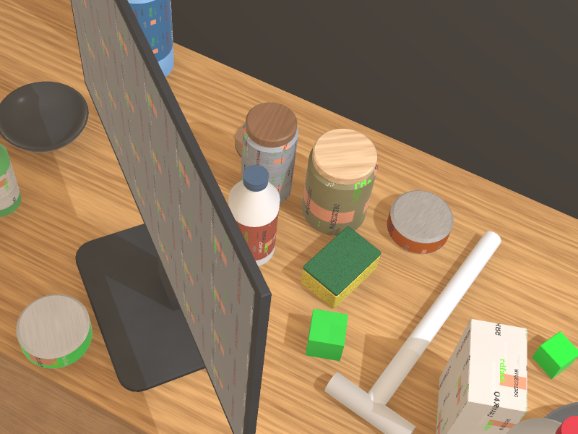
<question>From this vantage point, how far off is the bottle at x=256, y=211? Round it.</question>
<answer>~40 in</answer>
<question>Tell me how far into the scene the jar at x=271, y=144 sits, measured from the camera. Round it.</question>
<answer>~42 in</answer>
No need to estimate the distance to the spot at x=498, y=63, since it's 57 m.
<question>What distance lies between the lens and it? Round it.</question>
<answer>I think there's been a mix-up: it looks like 57 in, not 57 m.</answer>
